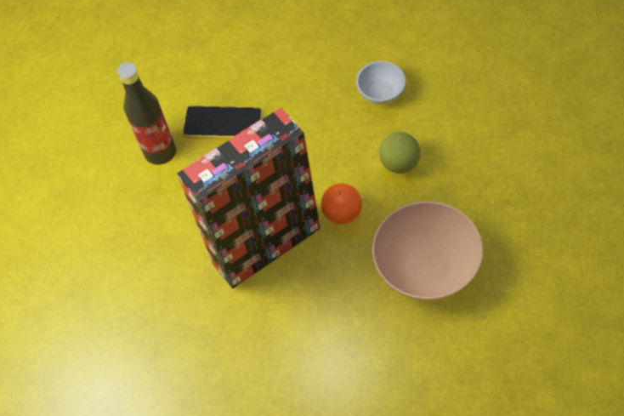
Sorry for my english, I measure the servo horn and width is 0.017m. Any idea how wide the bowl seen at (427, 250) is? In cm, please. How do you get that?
Distance ≈ 166.5 cm
Edge pixels: (372, 250), (482, 250)
Size in the image = 482 − 372 = 110 px
Focal length ≈ 990 px
True size = distance × size in the image ÷ focal length = 166.5 × 110 ÷ 990 = 18.5 cm
